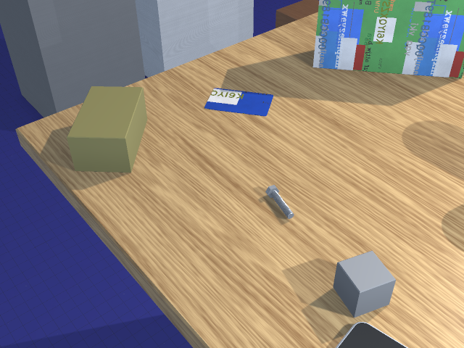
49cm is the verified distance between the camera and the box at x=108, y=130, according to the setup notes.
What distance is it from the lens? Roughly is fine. 49cm
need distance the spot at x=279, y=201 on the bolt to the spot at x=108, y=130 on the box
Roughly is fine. 16cm
